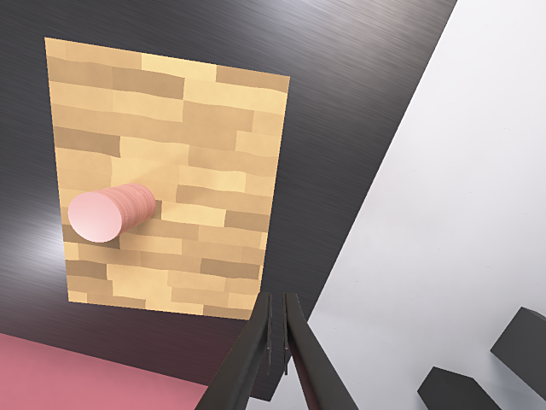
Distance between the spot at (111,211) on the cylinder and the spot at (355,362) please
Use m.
1.352 meters.
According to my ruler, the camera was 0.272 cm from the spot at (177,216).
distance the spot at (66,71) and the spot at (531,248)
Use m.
1.629 meters.
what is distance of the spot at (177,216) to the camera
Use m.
Roughly 0.272 meters. The 0.272 cm figure must have the wrong number or unit.
